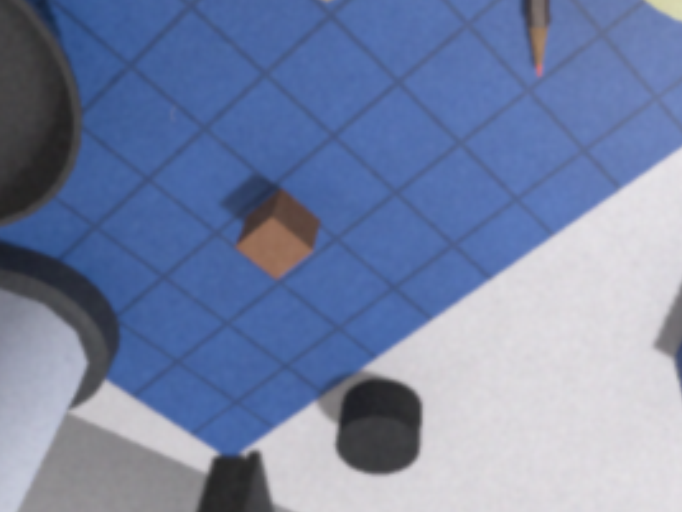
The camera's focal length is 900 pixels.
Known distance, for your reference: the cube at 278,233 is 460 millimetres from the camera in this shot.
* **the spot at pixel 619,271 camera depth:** 485 millimetres
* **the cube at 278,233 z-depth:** 460 millimetres
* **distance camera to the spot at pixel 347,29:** 420 millimetres
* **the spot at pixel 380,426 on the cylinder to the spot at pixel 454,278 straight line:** 100 millimetres
